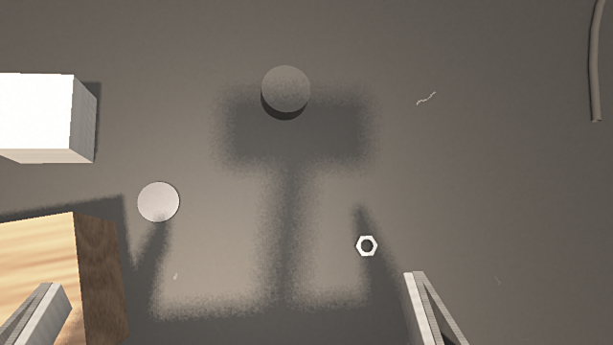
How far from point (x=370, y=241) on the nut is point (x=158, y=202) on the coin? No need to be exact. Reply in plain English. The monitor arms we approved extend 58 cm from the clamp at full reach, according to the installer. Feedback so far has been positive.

Measured in 3D, the distance from point (x=158, y=202) on the coin to point (x=370, y=241) on the nut is 11 cm.

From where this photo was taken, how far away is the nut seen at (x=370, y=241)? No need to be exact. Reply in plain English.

The z-distance from the camera to the nut seen at (x=370, y=241) is 21 cm.

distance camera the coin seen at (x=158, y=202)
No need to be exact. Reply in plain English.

The z-distance from the camera to the coin seen at (x=158, y=202) is 20 cm.

